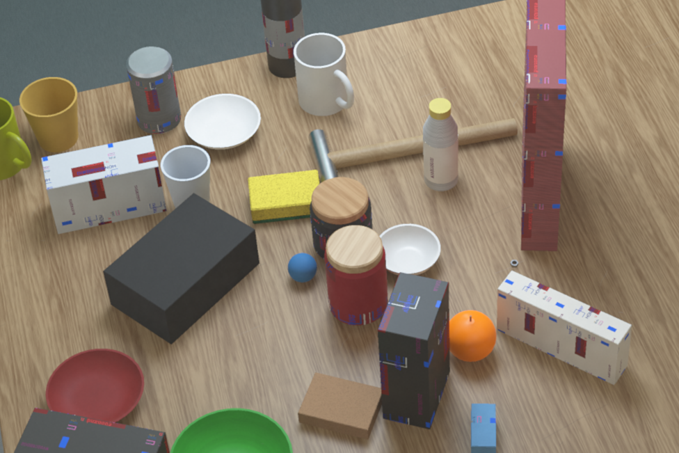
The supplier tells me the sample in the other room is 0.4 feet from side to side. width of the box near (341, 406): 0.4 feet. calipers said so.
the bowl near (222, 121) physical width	0.5 feet.
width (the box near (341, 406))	0.4 feet.
